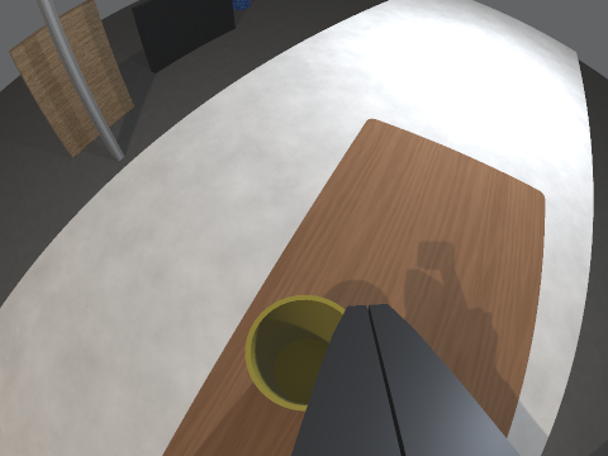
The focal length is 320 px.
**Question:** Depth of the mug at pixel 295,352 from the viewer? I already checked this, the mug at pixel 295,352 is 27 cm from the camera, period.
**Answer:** 27 cm

